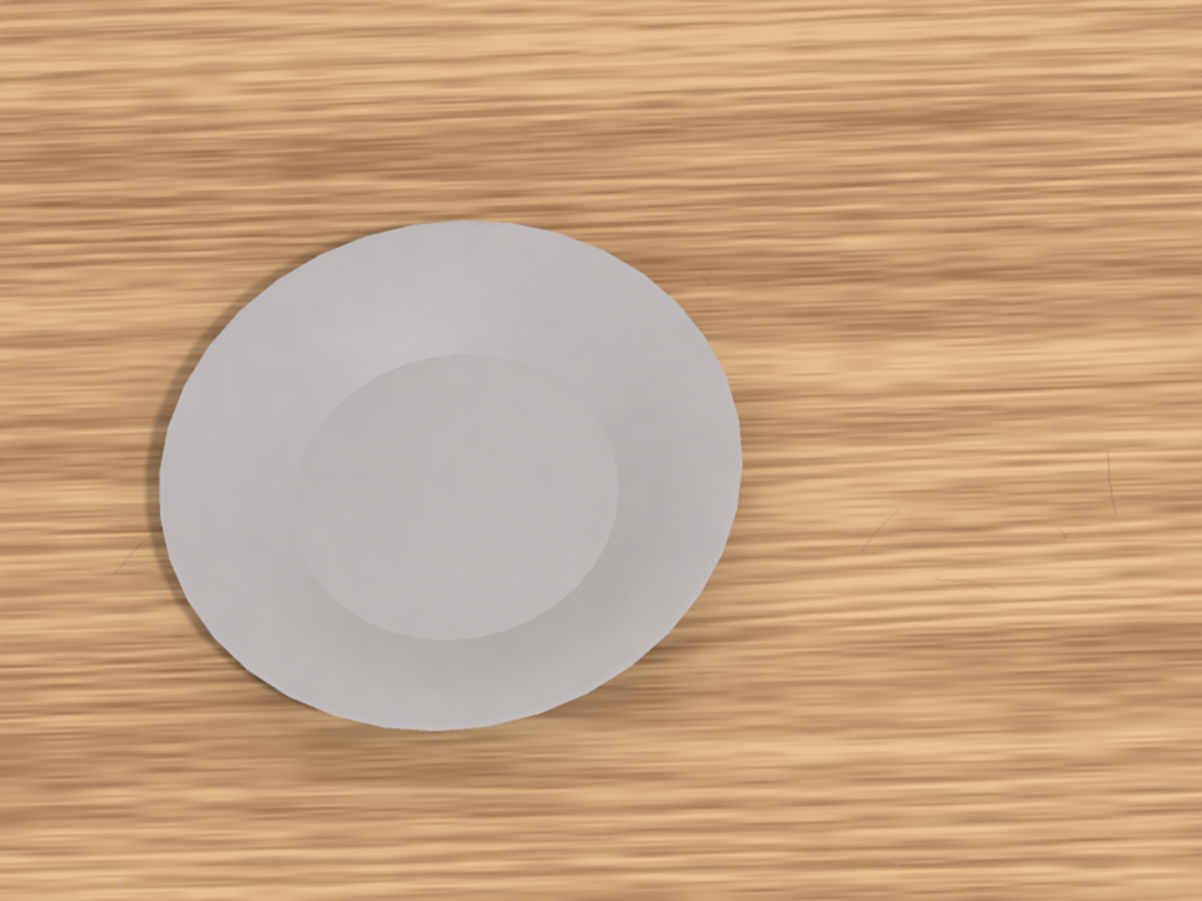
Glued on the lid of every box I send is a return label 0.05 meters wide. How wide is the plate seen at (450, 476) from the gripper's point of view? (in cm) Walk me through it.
Distance: about 136.1 cm
Edge pixels: (166, 546), (733, 404)
Span in the image = sqrt((733 - 166)^2 + (546 - 404)^2) = 585 px
Focal length: about 4710 px
True span = distance * span in the image / focal length = 136.1 * 585 / 4710 = 16.9 cm
